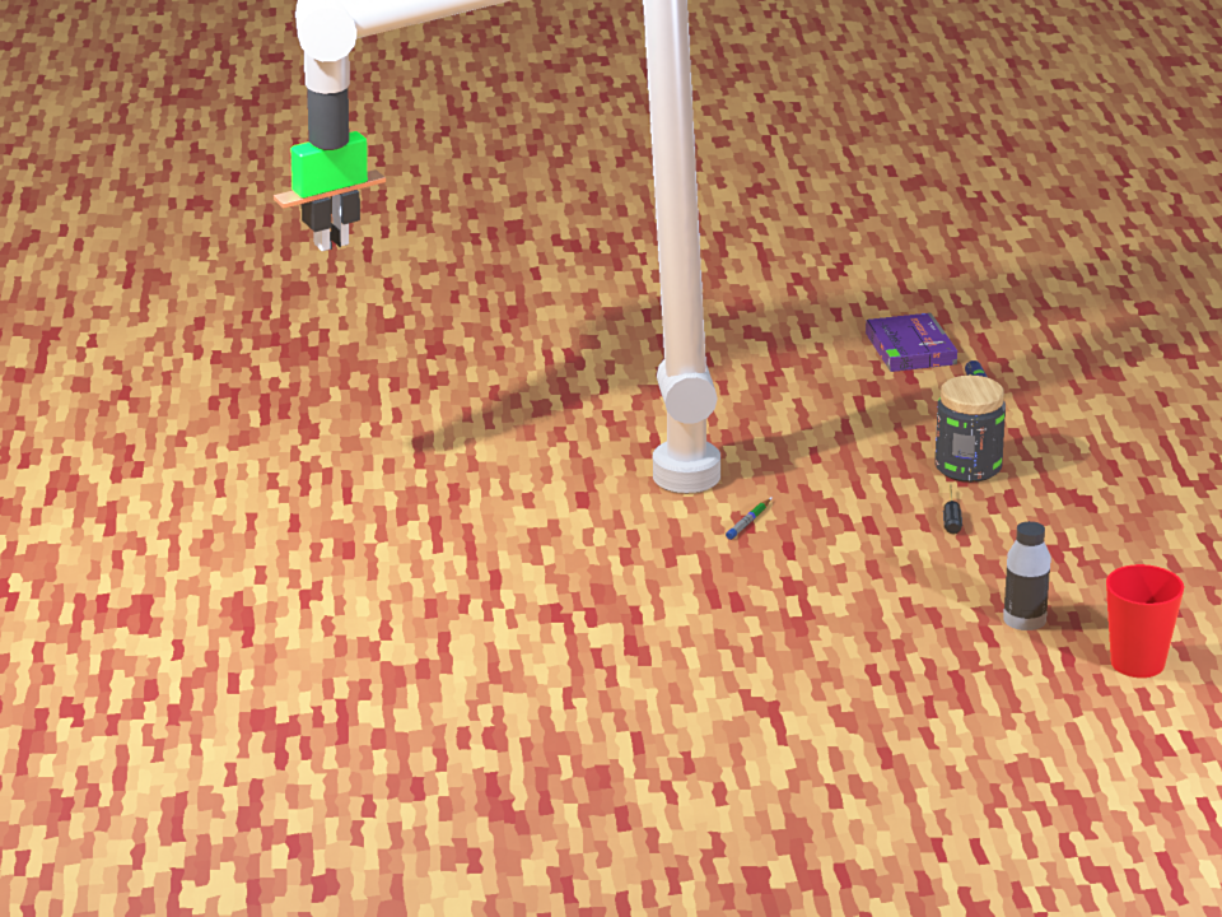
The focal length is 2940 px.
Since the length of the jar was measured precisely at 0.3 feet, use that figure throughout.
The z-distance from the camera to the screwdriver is 8.1 feet.
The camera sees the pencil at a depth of 8.2 feet.
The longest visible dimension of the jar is 0.3 feet.
